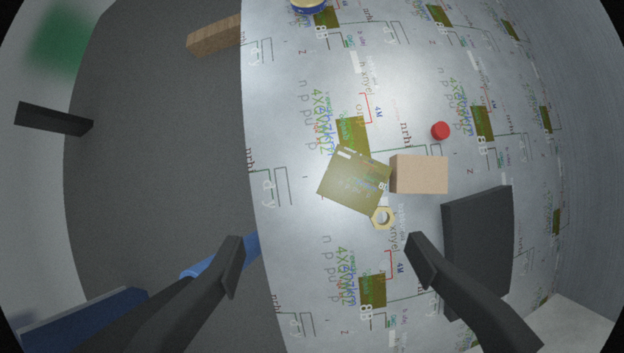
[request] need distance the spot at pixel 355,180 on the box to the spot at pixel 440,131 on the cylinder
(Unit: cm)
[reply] The vector from the spot at pixel 355,180 on the box to the spot at pixel 440,131 on the cylinder has a length of 18.8 centimeters.
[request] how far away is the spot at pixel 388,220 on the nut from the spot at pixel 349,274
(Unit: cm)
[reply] The distance from the spot at pixel 388,220 on the nut to the spot at pixel 349,274 is 12.4 centimeters.
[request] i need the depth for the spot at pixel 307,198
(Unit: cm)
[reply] In camera coordinates, the spot at pixel 307,198 has a depth of 37.1 centimeters.
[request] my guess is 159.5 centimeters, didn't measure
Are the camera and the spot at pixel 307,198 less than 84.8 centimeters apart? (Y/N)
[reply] Y
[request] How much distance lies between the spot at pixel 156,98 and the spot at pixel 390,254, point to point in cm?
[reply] Taking depth into account, the spot at pixel 156,98 and the spot at pixel 390,254 are 210.8 centimeters apart.
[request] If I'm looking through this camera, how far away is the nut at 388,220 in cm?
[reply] Measured from the camera, the nut at 388,220 is 34.2 centimeters away.
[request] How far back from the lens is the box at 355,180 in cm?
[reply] The box at 355,180 sits 32.7 centimeters from the camera.
